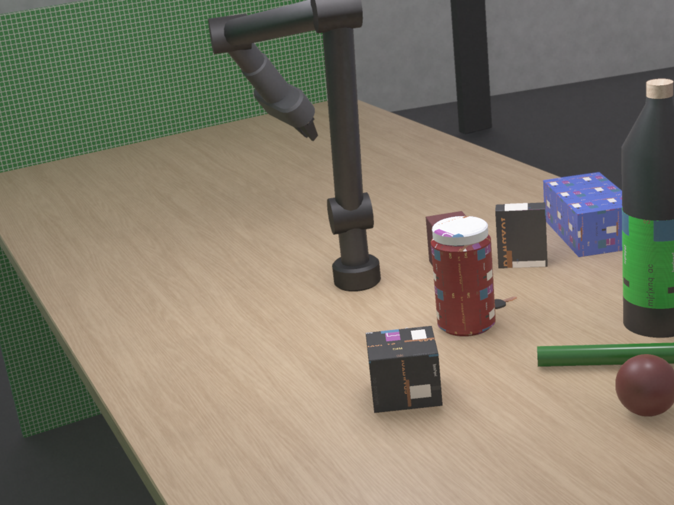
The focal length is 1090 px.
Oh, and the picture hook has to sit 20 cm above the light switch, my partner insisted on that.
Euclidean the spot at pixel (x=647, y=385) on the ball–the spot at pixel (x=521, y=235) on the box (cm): 46
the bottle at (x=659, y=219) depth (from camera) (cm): 128
